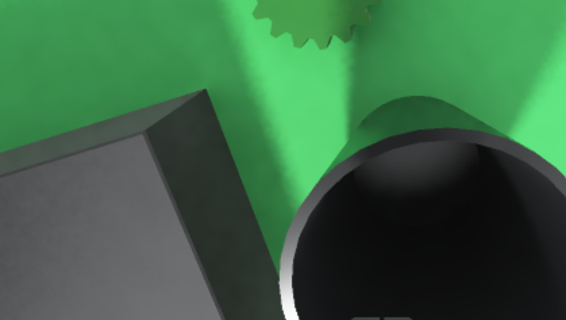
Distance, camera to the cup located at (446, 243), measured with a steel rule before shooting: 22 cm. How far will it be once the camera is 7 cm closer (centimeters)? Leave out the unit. 15
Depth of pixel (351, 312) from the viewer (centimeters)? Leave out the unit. 17.7
